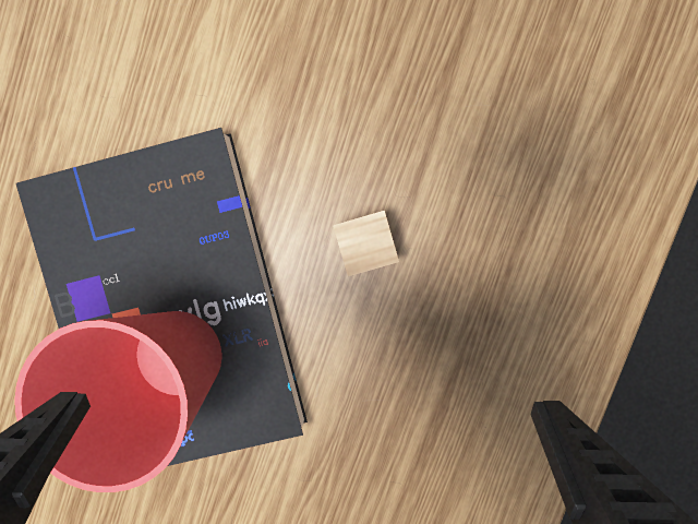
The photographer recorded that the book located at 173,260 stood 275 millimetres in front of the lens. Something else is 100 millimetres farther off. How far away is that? It works out to 375 millimetres.
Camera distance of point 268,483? 303 millimetres.
